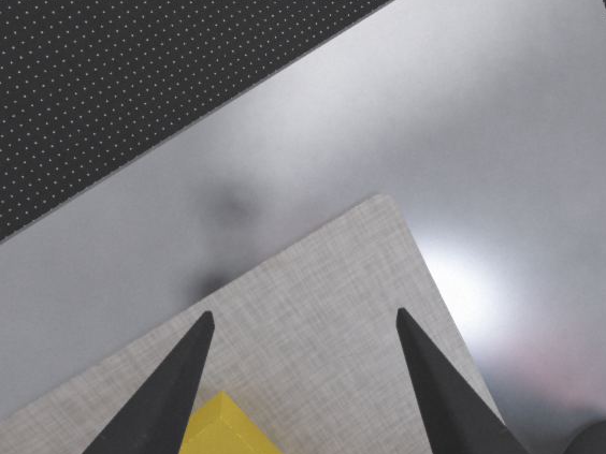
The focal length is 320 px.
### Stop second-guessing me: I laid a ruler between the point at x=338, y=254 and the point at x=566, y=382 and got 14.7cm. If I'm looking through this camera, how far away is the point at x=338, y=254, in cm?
12.9cm from the camera.

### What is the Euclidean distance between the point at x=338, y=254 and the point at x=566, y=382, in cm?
It comes to 14.7cm.

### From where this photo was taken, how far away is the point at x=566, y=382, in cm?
The camera is 16.3cm from the point at x=566, y=382.

